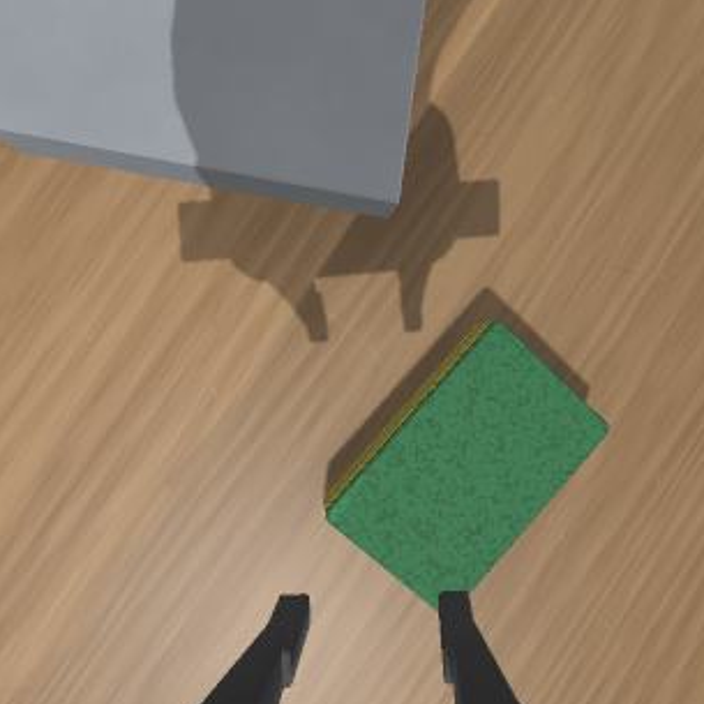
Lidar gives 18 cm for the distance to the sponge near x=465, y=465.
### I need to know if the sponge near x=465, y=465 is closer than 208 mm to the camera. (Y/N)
Y

